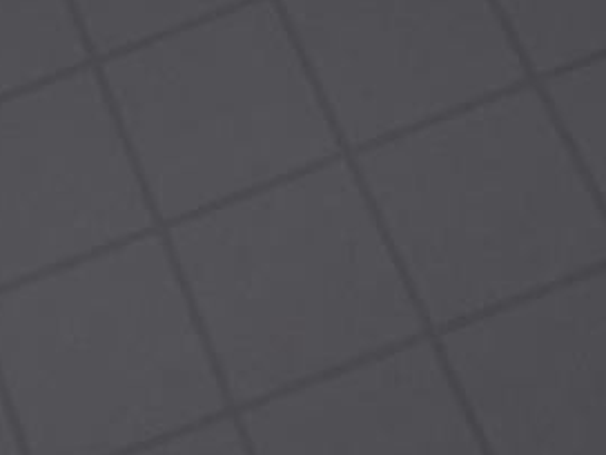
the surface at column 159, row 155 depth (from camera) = 20.8 cm
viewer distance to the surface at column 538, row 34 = 21.5 cm
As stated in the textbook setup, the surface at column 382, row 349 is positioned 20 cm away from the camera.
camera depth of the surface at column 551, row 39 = 21.9 cm
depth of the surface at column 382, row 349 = 20 cm
